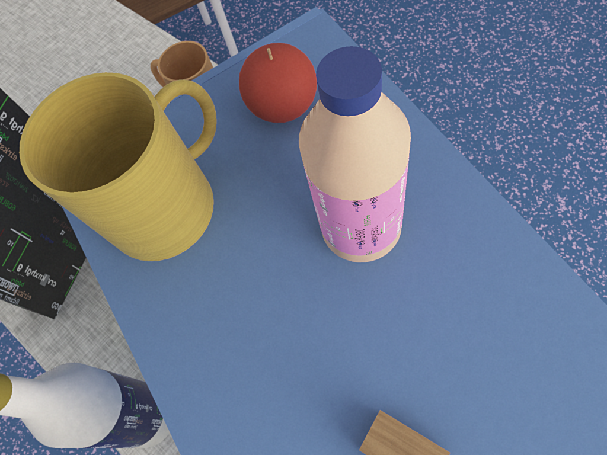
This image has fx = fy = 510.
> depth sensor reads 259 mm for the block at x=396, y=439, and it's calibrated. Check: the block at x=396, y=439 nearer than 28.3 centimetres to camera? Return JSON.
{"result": true}
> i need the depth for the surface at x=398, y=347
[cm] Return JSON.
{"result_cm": 29}
